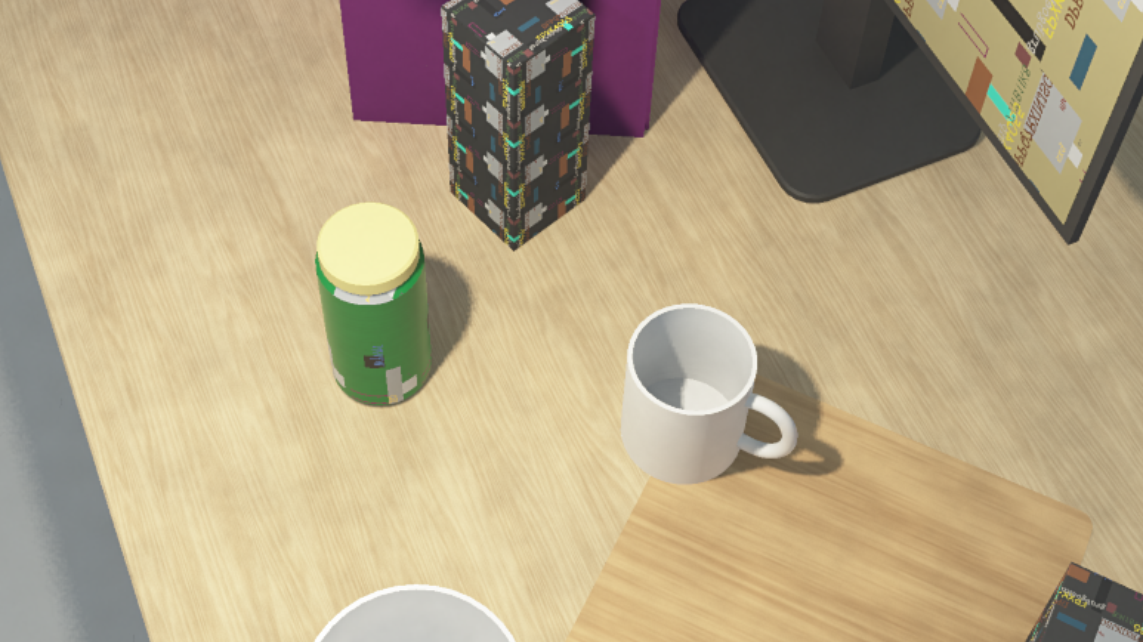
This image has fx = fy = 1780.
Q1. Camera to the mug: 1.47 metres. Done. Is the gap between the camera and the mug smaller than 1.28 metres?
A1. No.

